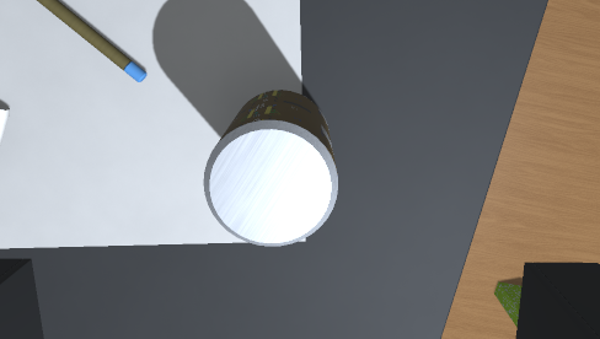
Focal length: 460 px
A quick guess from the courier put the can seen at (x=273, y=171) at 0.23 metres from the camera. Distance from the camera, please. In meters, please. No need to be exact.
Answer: 0.25 metres.
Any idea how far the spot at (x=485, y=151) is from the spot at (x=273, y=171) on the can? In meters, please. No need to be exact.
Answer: 0.19 metres.
